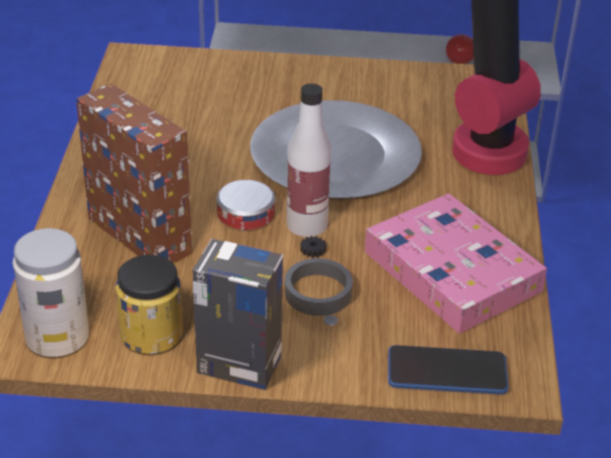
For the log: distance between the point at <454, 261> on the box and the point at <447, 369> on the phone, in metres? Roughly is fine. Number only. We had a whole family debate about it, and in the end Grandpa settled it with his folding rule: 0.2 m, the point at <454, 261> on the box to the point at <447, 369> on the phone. 0.2
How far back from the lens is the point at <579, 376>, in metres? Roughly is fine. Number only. 3.1
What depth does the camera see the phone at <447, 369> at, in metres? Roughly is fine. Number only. 1.8
